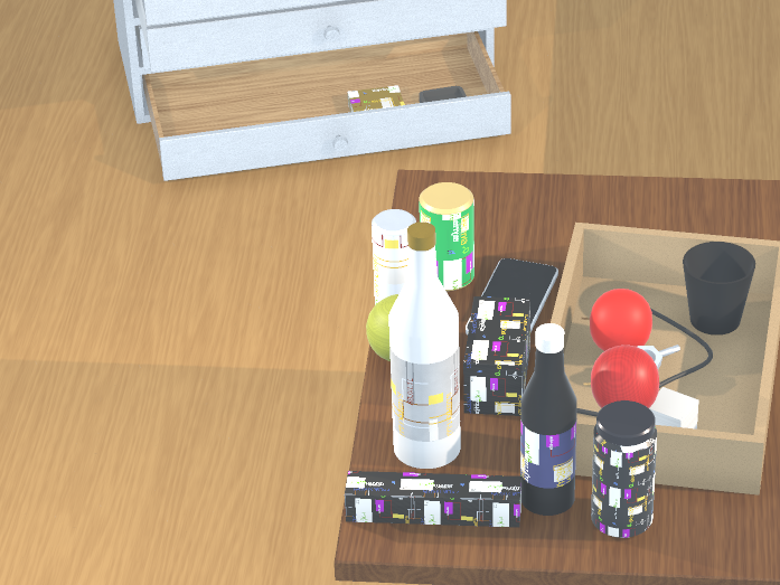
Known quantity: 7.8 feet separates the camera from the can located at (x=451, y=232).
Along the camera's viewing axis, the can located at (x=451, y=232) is 7.8 feet out.
